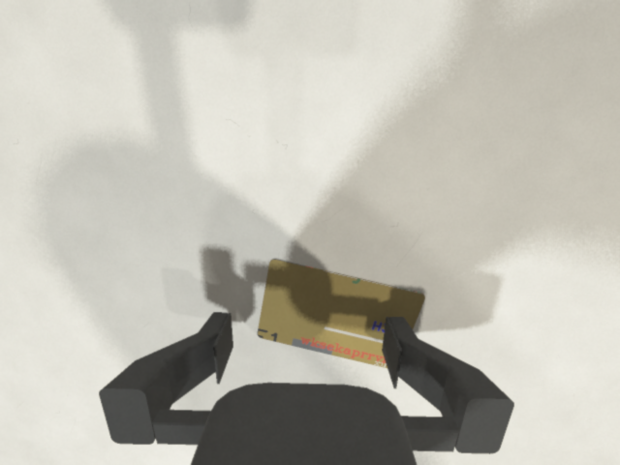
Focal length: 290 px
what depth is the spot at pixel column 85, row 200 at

Somewhere near 15.7 cm.

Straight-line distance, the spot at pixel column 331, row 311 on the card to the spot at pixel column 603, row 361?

Just about 15 cm.

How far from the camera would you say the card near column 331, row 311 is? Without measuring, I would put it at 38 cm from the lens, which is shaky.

16.4 cm or so.

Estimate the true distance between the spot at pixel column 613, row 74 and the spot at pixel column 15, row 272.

They're about 32 cm apart.

